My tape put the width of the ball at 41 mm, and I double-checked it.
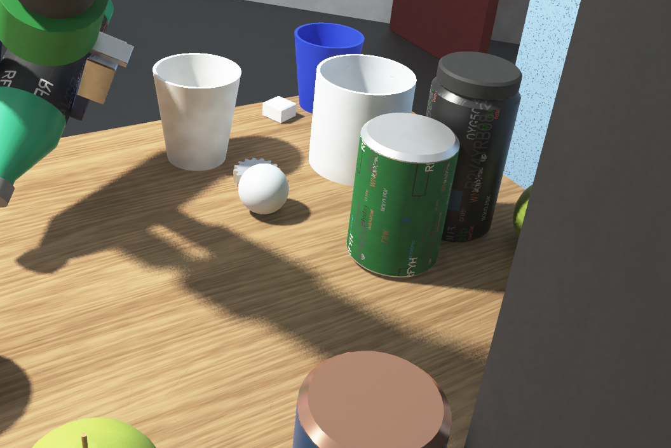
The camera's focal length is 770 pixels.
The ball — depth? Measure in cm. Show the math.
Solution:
Physical size = 4.1 cm (given)
Edge pixels: (238, 189), (288, 189)
Size in pixels = 288 - 238 = 50 px
Distance from the camera = focal length * physical size / size in pixels = 770 * 4.1 / 50 = 63.1 cm
